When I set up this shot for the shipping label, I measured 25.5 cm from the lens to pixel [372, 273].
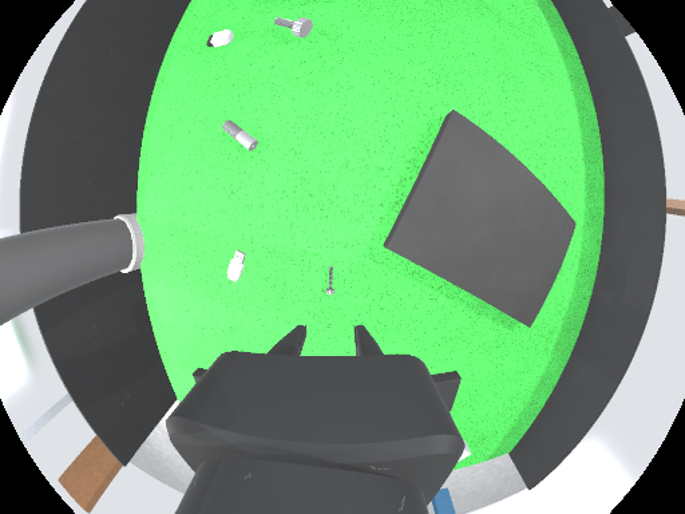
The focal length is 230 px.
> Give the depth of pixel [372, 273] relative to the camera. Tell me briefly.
Based on your figure, 25.5 cm.
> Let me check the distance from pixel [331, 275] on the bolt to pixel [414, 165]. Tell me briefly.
It comes to 15.2 cm.
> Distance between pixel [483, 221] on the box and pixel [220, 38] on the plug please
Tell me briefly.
Straight line: 41.4 cm.
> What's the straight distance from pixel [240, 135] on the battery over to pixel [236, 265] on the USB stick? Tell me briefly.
14.8 cm
